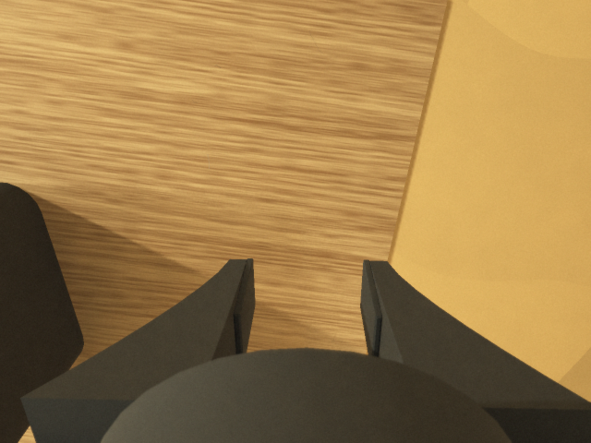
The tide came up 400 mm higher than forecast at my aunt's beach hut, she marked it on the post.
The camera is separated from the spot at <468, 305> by 221 mm.
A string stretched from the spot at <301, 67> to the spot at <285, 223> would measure 67 mm.
